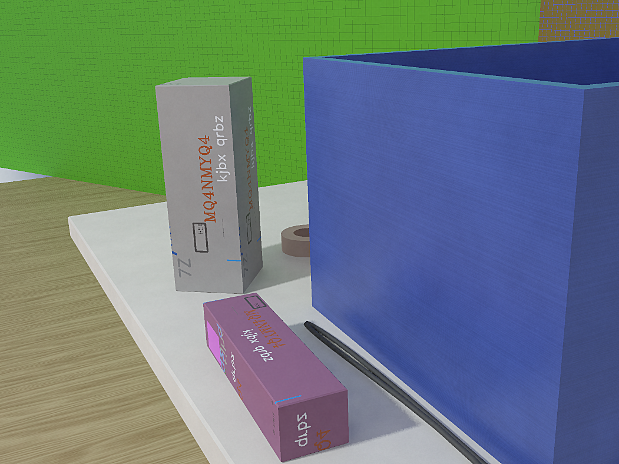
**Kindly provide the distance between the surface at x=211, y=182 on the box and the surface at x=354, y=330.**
19.2 centimetres

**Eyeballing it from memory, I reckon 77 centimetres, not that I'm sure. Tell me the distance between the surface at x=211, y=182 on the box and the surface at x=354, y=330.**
19.2 centimetres

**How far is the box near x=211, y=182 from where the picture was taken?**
63.7 centimetres

